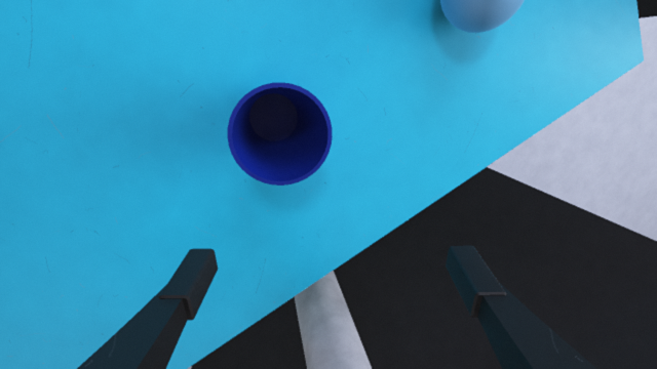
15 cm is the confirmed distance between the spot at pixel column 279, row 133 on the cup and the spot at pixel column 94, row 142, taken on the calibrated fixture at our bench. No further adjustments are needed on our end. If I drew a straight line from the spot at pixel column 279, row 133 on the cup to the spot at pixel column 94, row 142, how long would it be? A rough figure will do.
15 cm
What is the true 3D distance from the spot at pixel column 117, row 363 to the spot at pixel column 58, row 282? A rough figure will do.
32 cm
